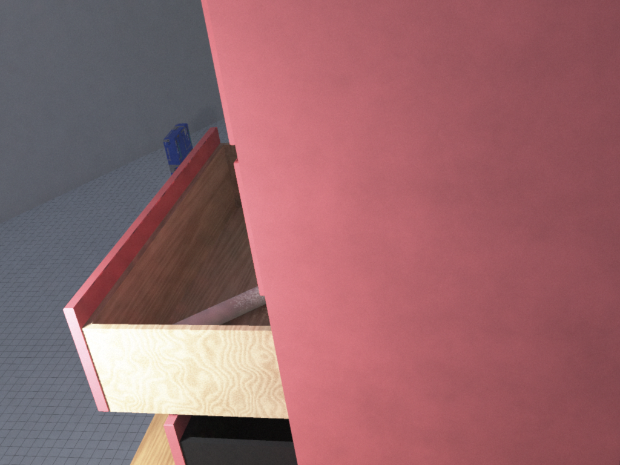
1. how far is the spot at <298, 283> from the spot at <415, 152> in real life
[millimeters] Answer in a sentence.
Between the spot at <415, 152> and the spot at <298, 283>, the distance is 166 mm.
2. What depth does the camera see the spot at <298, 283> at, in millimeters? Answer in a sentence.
Measured from the camera, the spot at <298, 283> is 685 mm away.
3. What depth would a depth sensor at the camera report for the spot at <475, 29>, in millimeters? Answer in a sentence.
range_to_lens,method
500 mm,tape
The spot at <475, 29> has a depth from the camera of 500 mm.
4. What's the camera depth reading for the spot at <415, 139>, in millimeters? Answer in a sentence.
The spot at <415, 139> has a depth from the camera of 546 mm.
